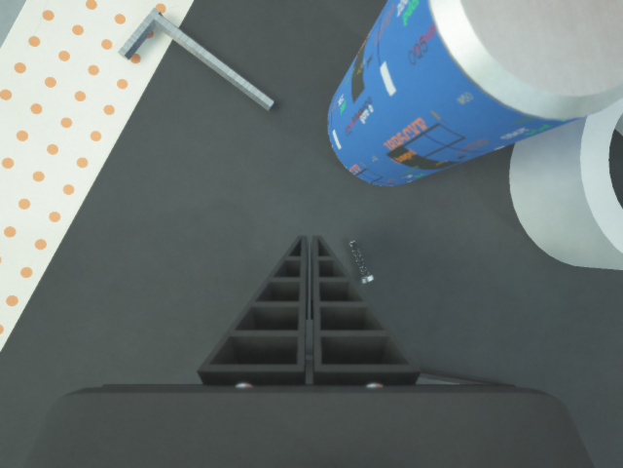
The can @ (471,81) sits 8.8 cm from the camera.
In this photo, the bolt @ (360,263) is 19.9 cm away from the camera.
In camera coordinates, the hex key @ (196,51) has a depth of 18.7 cm.
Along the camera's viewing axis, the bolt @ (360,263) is 19.9 cm out.
